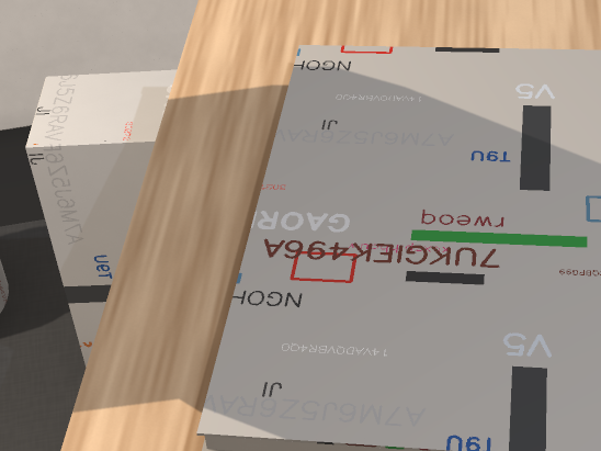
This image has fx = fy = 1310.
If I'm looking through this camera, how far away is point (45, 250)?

846 millimetres

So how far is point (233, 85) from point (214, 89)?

8 millimetres

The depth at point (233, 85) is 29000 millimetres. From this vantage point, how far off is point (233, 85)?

It looks closer to 537 millimetres, so I'd double-check that 29000 millimetres.

